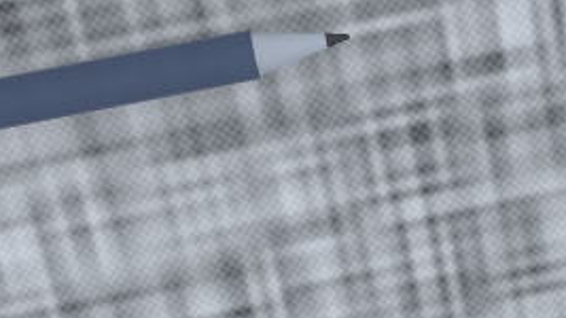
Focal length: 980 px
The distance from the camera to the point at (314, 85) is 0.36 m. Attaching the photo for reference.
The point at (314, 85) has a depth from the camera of 0.36 m.
